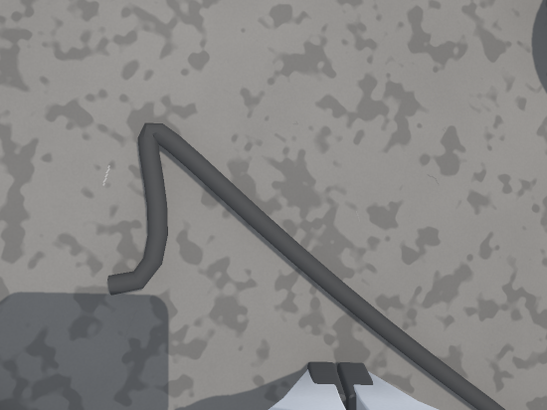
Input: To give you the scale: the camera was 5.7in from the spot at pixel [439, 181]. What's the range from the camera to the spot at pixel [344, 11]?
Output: 5.5in.
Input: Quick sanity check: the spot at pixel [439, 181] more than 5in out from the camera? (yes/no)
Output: Yes
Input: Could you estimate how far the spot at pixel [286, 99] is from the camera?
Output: 5.3in.
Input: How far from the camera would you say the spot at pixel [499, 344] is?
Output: 5.8in.
